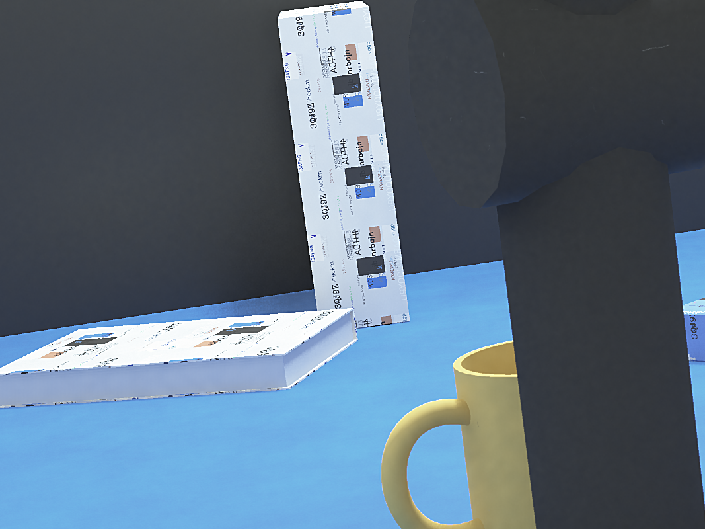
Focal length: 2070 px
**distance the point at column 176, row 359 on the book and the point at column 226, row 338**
Roughly 2.2 in.

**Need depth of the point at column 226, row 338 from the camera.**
Its depth is about 50.6 in.

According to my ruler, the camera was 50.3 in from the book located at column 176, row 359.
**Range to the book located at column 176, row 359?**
It's 50.3 in away.

